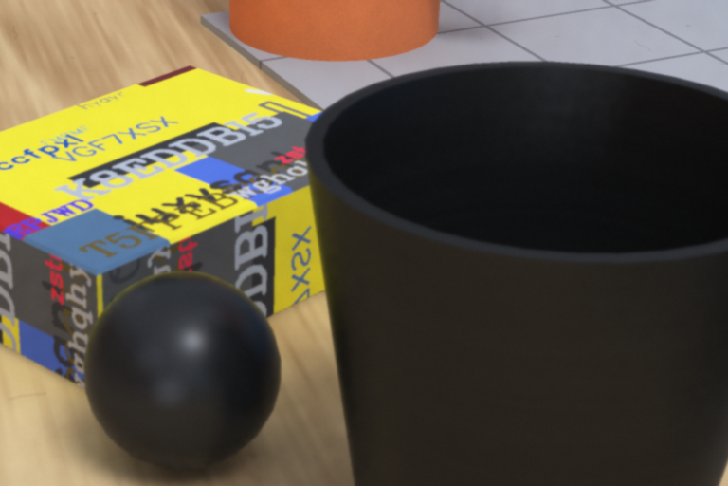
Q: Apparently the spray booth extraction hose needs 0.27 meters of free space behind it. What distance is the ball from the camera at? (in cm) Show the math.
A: True size ≈ 3.7 cm
Edges: (83, 370), (280, 370)
Apparent size = 280 - 83 = 197 px
Focal length ≈ 1830 px
Distance = focal length * true size / apparent size = 1830 * 3.7 / 197 = 34.4 cm
